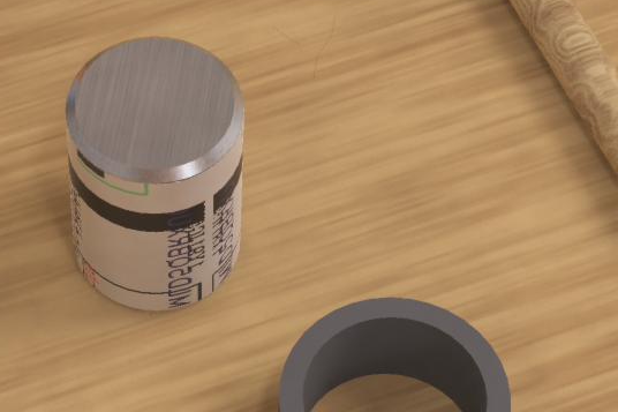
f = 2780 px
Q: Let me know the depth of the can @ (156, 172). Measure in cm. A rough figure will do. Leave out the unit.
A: 113
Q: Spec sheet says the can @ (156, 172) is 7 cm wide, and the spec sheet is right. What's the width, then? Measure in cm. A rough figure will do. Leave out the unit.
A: 7
